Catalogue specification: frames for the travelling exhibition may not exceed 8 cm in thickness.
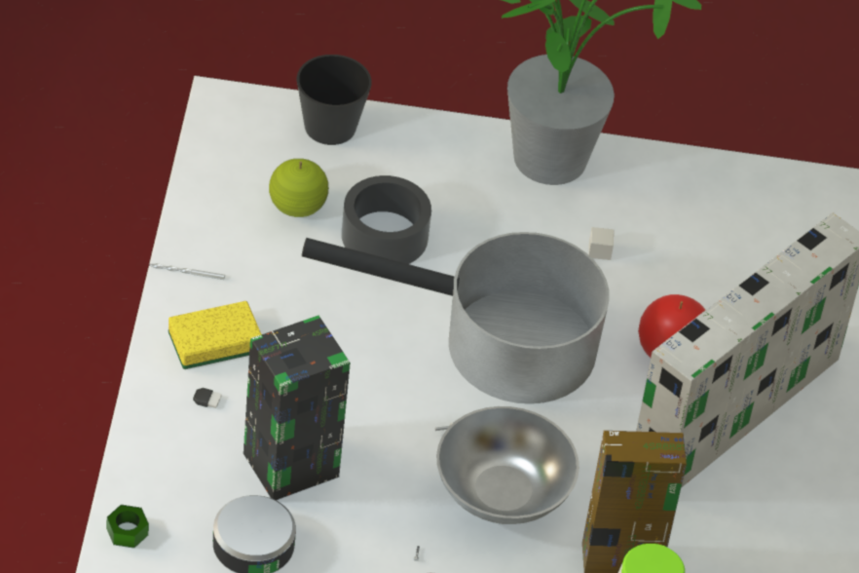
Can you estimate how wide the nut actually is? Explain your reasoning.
Distance ≈ 324.8 cm
Edges: (106, 523), (148, 529)
Size in pixels = √((148 − 106)² + (529 − 523)²) = 42 px
Focal length ≈ 3160 px
Physical size = distance × size in pixels ÷ focal length = 324.8 × 42 ÷ 3160 = 4.3 cm
